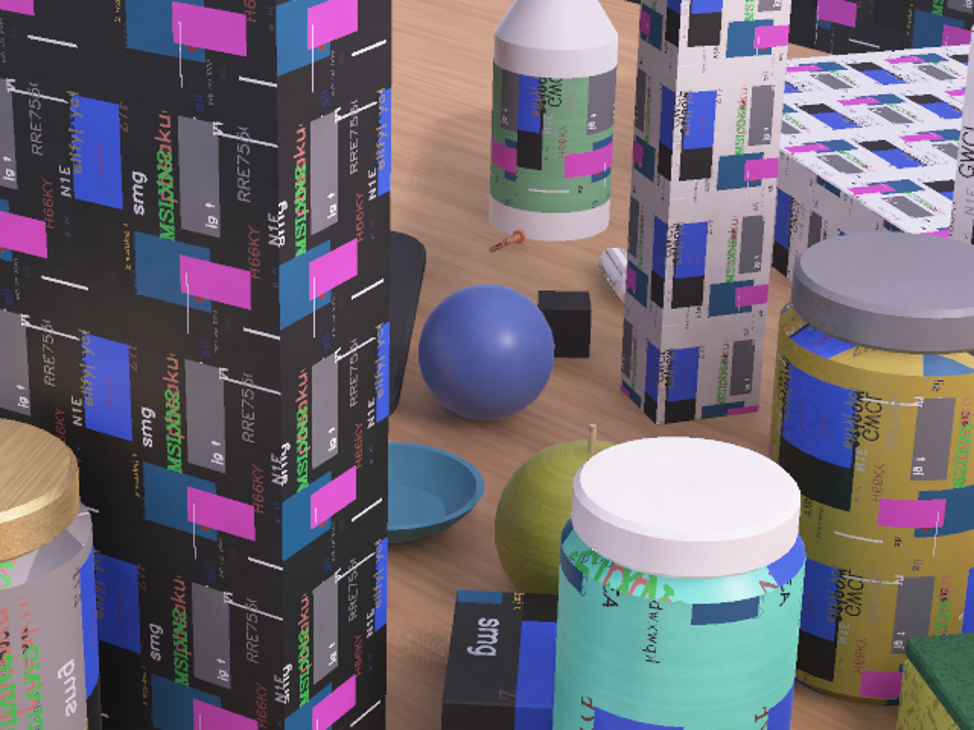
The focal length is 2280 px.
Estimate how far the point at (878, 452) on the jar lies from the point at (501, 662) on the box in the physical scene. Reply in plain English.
Going straight from the point at (501, 662) on the box to the point at (878, 452) on the jar covers 5.4 in.
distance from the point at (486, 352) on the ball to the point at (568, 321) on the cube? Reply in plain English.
A straight line from the point at (486, 352) on the ball to the point at (568, 321) on the cube would be 3.9 in long.
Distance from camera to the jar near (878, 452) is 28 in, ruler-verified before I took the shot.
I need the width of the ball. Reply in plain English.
The physical width of the ball comes out to 2.2 in.
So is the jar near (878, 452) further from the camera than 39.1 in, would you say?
No
